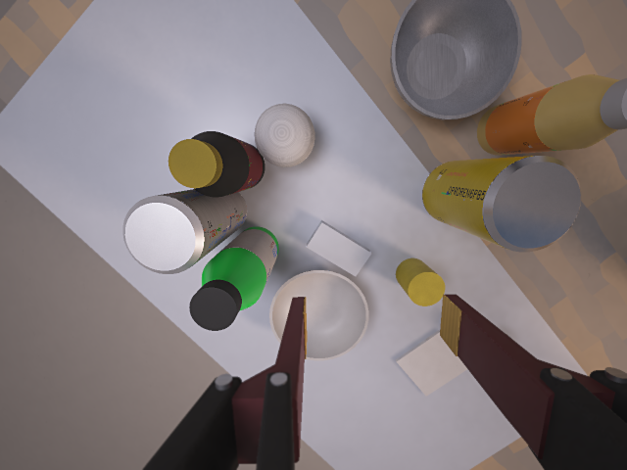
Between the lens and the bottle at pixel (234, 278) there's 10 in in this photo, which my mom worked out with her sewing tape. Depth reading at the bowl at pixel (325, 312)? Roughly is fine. 17 in
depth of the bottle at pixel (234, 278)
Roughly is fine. 10 in
